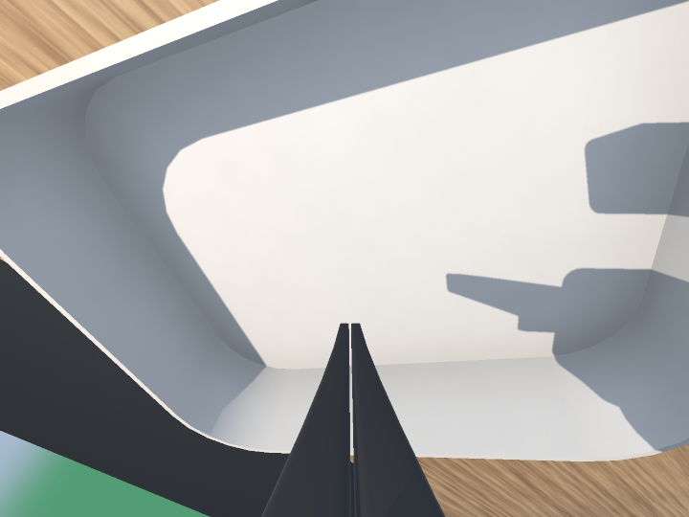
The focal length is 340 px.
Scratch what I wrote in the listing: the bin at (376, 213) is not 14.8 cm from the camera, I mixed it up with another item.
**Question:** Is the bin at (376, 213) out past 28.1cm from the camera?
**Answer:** Nope

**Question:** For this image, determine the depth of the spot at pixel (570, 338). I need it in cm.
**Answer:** Depth: 21cm.

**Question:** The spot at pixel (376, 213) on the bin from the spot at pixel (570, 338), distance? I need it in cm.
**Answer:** 14.7cm

